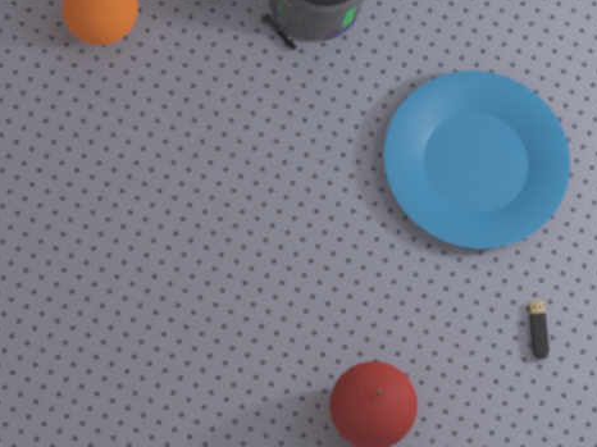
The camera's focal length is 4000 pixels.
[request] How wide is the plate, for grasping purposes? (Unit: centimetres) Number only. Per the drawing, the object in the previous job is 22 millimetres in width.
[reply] 17
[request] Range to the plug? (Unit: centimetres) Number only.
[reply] 357
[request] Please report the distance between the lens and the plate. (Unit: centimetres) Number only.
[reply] 363
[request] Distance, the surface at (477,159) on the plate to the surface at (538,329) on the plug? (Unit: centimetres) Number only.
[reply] 17
